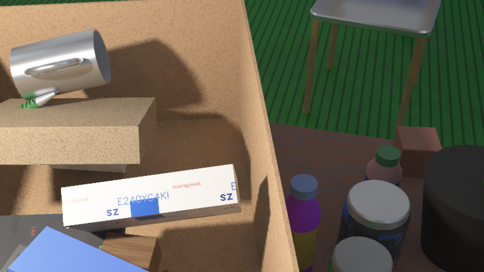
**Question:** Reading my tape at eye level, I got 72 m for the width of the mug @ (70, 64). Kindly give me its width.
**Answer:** I think there's been a mix-up: it looks like 72 mm, not 72 m.

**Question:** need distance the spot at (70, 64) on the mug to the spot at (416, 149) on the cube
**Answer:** 485 mm.

